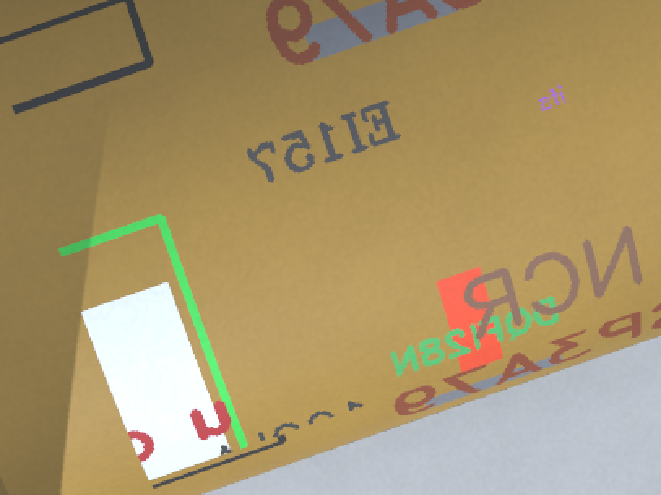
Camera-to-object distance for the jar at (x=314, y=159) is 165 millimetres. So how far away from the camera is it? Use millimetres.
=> Measured from the camera, the jar at (x=314, y=159) is 165 millimetres away.
